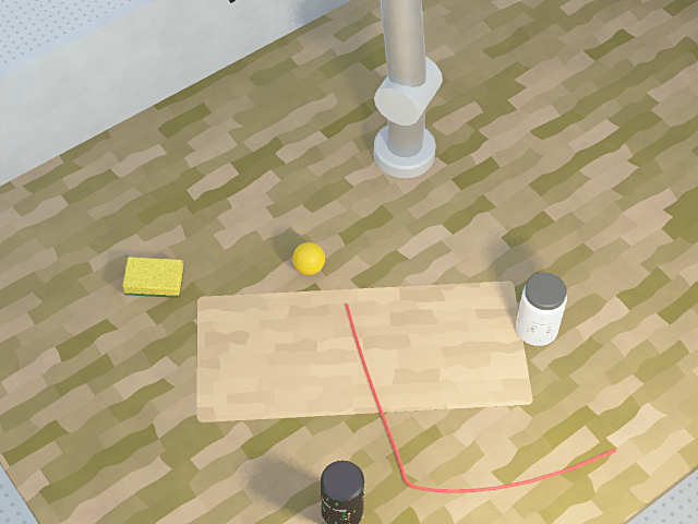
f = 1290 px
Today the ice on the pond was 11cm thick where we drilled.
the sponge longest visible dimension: 10cm
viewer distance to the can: 191cm
